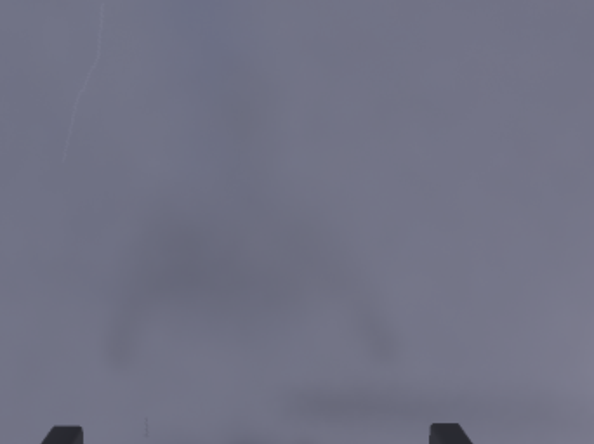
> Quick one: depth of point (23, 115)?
6.2 inches.
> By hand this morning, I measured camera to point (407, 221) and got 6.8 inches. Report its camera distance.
6.8 inches.
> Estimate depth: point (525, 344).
7.2 inches.
